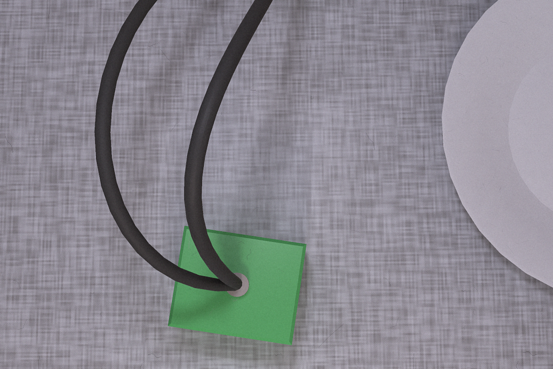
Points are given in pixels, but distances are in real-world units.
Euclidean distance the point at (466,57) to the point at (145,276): 0.27 m
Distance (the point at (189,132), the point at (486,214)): 0.21 m
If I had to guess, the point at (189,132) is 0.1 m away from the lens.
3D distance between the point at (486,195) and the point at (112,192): 0.28 m
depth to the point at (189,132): 0.58 m
